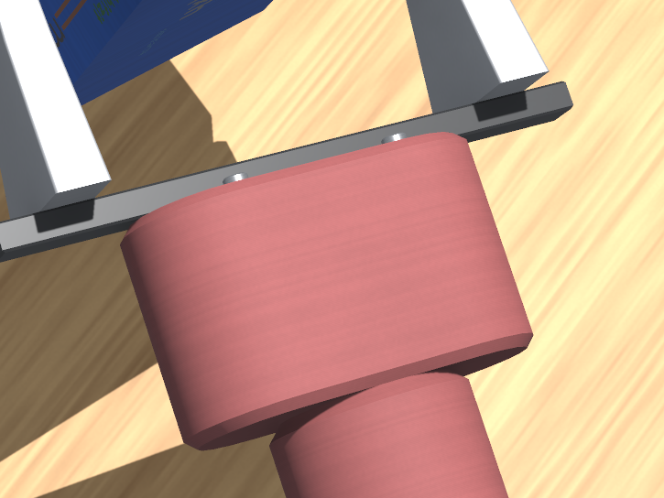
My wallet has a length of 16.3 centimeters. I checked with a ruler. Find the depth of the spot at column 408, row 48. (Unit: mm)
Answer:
That's 698 millimeters.
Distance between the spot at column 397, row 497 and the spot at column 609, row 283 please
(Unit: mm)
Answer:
~177 millimeters
